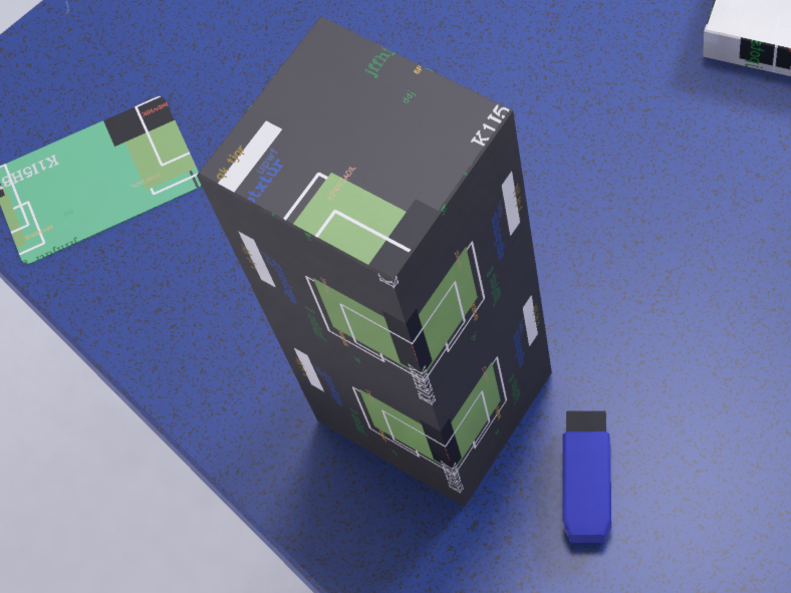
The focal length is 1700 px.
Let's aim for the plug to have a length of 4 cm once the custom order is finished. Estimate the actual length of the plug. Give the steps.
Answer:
Depth ≈ 66.4 cm
Opposite edges: (586, 410), (586, 542)
Span in pixels = 542 - 410 = 132 px
Real span = depth * span in pixels / focal length = 66.4 * 132 / 1700 = 5.2 cm
